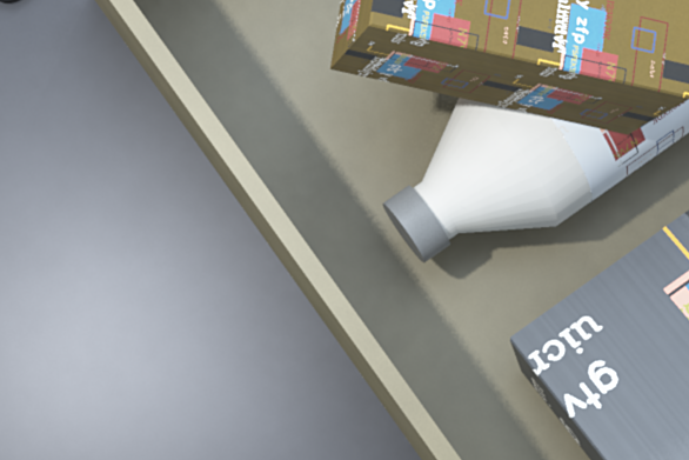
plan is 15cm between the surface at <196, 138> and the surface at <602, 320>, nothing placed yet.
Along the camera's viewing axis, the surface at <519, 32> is 67.6cm out.
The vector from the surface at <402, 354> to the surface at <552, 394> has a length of 7.7cm.
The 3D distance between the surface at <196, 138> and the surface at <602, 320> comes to 18.4cm.
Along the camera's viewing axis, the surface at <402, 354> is 79.8cm out.
